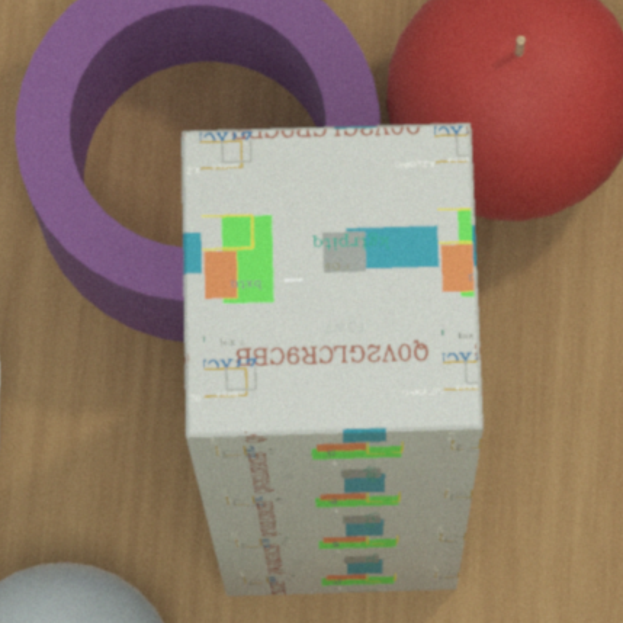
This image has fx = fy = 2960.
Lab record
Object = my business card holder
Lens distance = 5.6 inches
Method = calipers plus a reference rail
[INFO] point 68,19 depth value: 35 inches
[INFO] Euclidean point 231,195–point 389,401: 2.5 inches
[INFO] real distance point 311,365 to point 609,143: 8.2 inches
